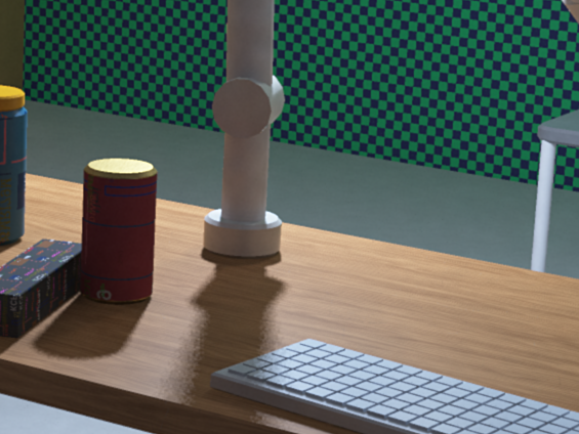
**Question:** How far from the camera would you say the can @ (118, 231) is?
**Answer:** 1.69 meters

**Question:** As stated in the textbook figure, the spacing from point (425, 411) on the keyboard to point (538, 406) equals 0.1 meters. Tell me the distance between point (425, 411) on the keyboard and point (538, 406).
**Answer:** 0.1 meters

